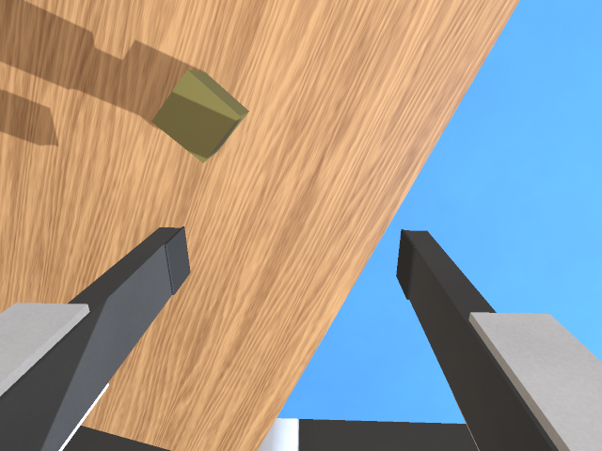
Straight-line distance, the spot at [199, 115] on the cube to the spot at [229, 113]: 0.7 inches.
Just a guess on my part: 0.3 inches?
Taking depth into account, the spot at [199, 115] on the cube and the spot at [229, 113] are 0.7 inches apart.
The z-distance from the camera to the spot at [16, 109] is 8.8 inches.
